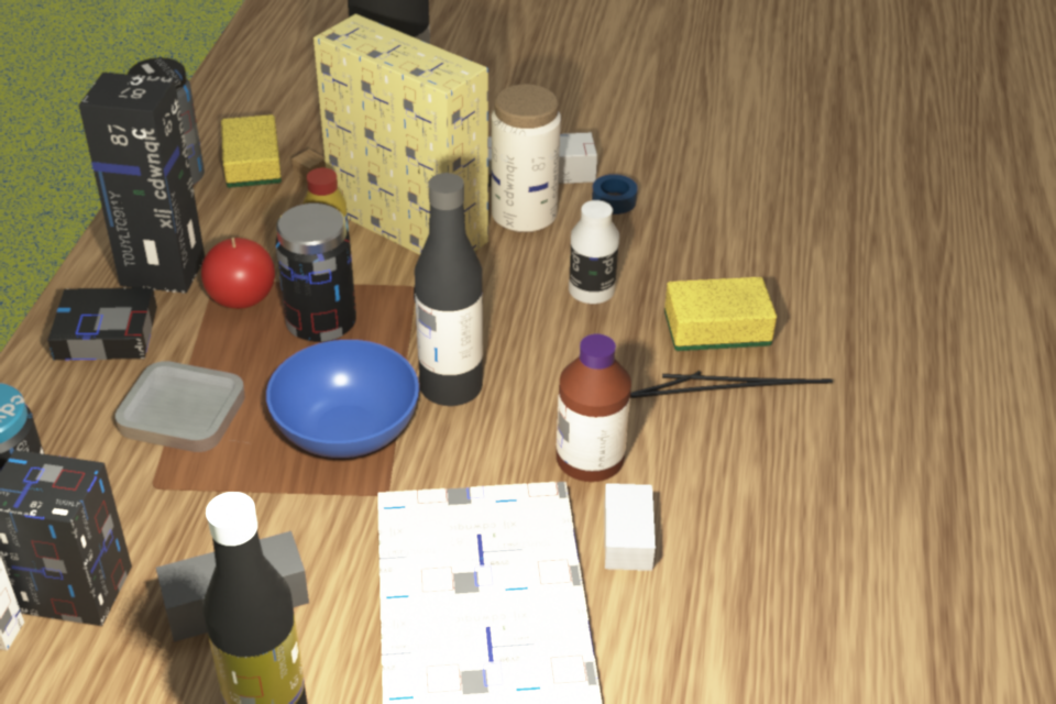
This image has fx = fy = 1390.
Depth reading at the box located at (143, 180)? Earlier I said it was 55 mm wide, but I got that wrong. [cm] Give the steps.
Real size ≈ 9.0 cm
Opposite edges: (97, 190), (191, 174)
Size in pixels = √((191 - 97)² + (190 - 174)²) = 95 px
Distance from the camera = focal length · real size / size in pixels = 1390 · 9.0 / 95 = 131.7 cm
